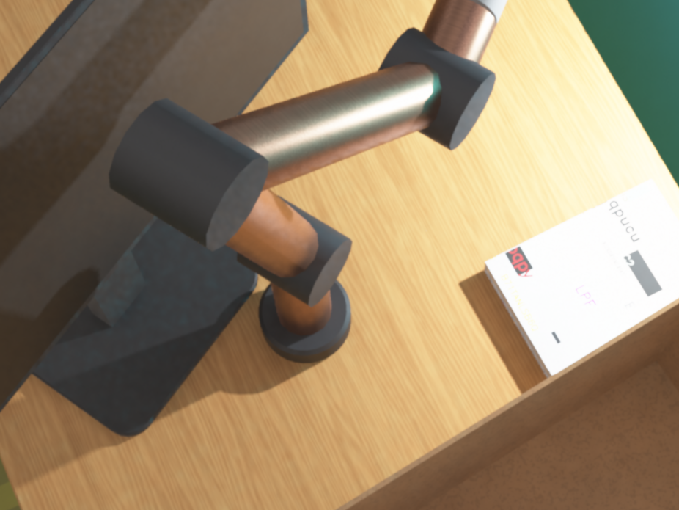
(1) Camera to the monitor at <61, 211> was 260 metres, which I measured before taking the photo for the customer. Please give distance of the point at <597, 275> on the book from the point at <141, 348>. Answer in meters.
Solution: 0.457 metres
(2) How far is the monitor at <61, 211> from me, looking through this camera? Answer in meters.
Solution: I think there's been a mix-up: it looks like 1.143 metres, not 260 metres.
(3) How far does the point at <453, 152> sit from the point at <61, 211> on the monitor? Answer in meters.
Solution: 0.491 metres
